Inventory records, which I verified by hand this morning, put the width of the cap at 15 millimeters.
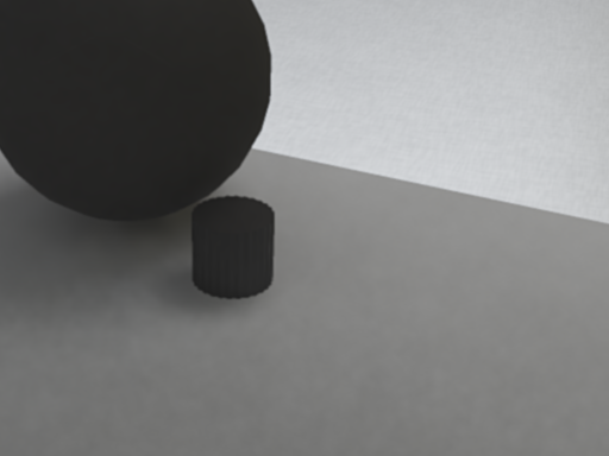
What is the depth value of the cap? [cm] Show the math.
Physical size ~ 1.5 cm (as stated)
Endpoints: (192, 247), (272, 247)
Size in the image = 272 - 192 = 80 px
Focal length ~ 1260 px
Depth = focal length * physical size / size in the image = 1260 * 1.5 / 80 = 23.6 cm
